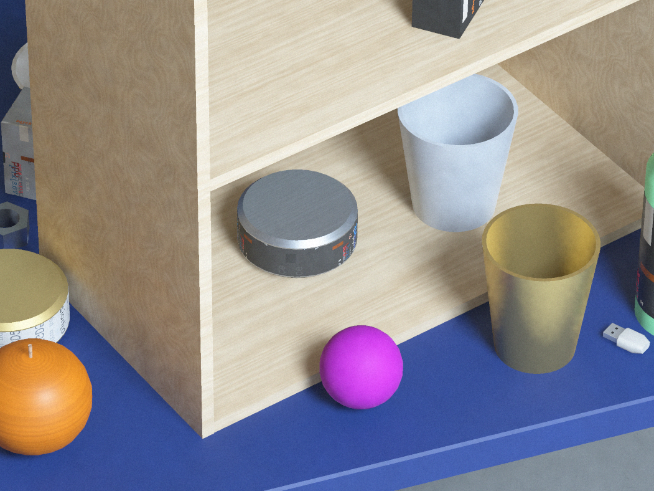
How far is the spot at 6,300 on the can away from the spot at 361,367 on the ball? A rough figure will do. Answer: 26 cm
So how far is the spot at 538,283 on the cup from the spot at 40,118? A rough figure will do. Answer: 36 cm
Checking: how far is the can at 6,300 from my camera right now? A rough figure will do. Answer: 258 cm
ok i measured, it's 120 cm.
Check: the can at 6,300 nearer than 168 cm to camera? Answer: Yes
